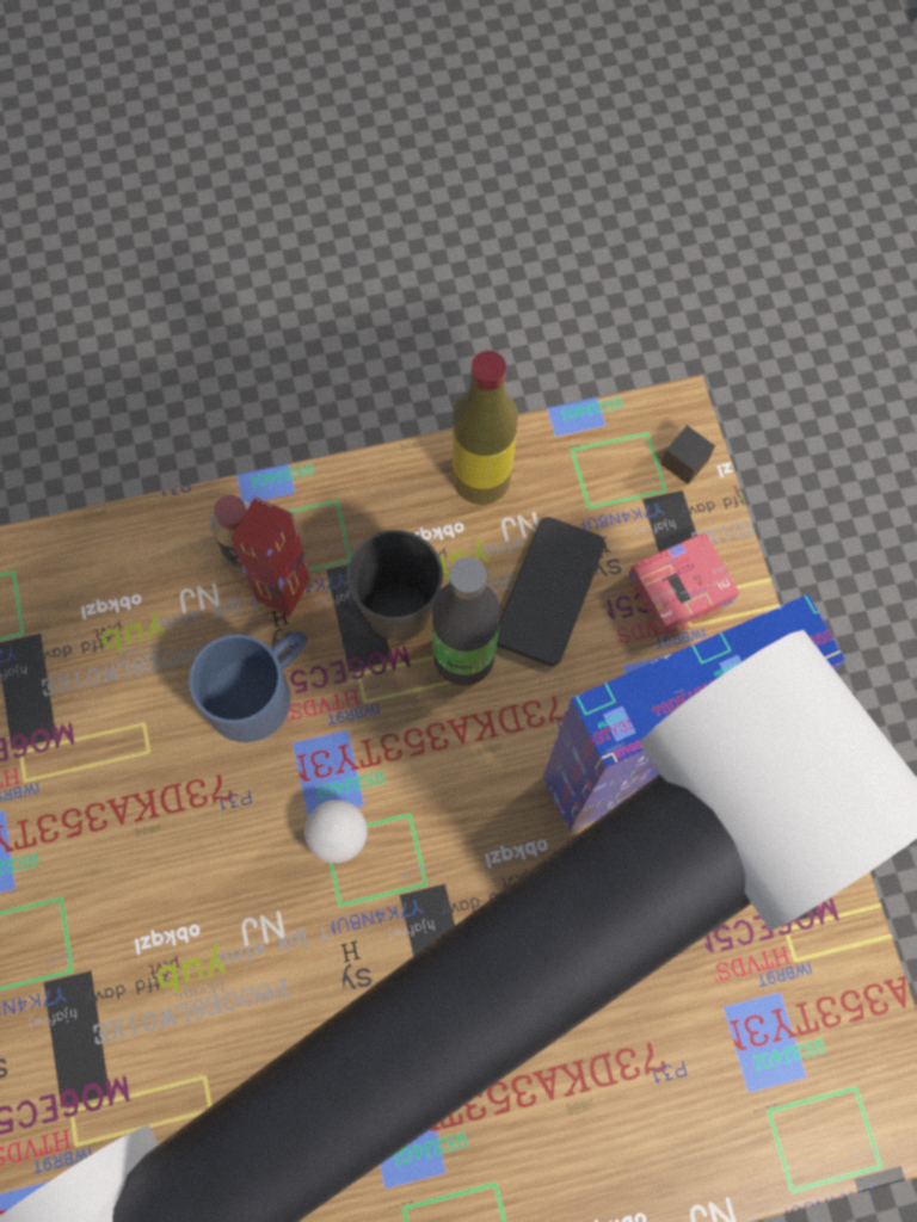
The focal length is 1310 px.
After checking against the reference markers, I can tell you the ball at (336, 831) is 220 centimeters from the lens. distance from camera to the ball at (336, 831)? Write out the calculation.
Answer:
Depth ~ 220.0 cm (as stated)
Answer: 220.0 cm
